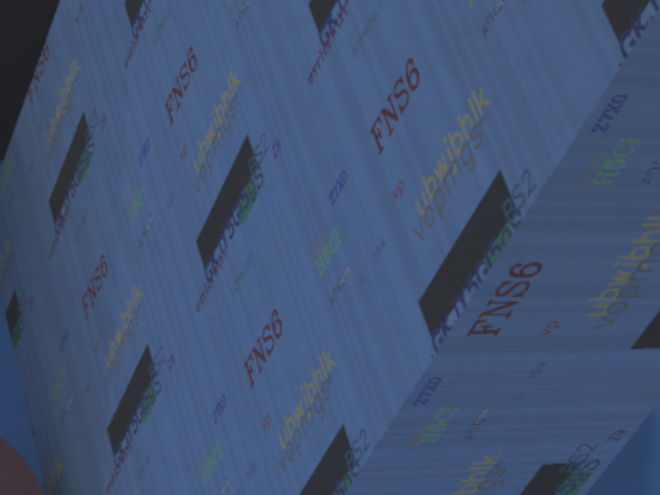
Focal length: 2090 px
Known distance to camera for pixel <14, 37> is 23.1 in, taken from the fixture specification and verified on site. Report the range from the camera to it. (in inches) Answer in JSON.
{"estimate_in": 23.1}
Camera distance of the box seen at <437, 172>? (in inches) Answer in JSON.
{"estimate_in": 14.2}
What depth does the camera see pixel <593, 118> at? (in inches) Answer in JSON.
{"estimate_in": 12.6}
